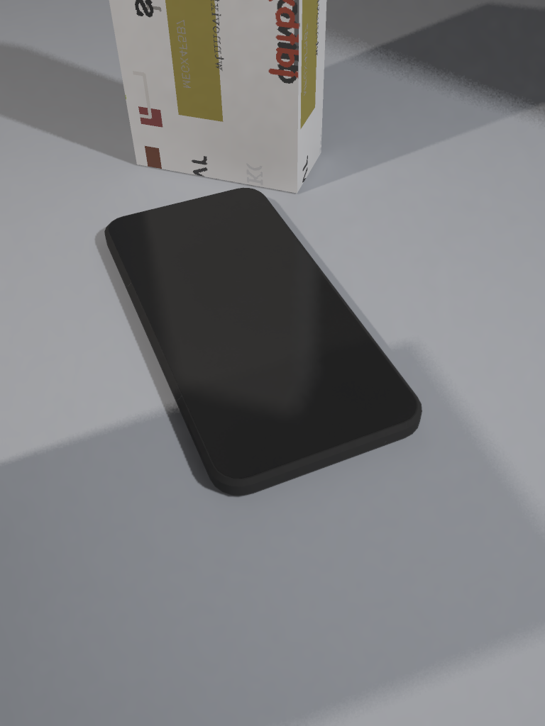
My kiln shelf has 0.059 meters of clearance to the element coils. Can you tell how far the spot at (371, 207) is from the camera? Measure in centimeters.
~33.4 cm

